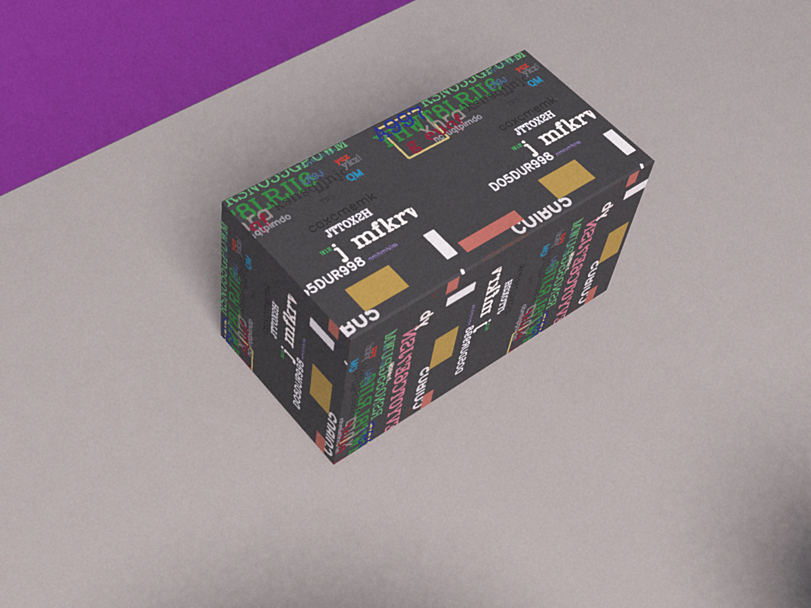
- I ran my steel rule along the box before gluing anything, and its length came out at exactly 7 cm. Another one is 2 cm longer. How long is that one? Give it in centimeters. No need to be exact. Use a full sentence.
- It works out to 9 cm.
